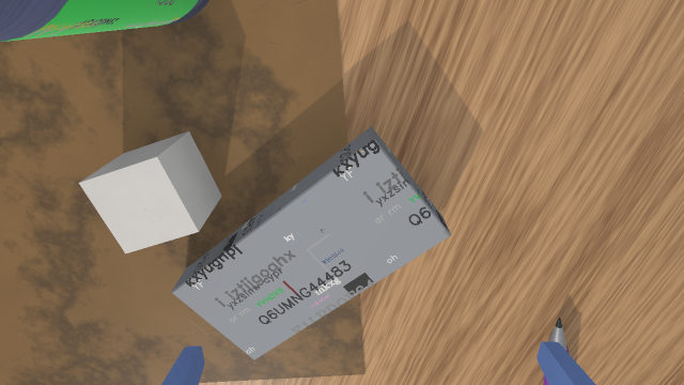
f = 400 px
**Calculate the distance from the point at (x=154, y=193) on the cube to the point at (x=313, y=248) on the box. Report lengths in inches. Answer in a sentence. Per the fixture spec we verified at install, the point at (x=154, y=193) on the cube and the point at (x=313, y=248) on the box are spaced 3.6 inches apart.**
The point at (x=154, y=193) on the cube and the point at (x=313, y=248) on the box are 3.6 inches apart.

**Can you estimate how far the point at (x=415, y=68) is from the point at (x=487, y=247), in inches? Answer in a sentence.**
The point at (x=487, y=247) and the point at (x=415, y=68) are 5.1 inches apart.

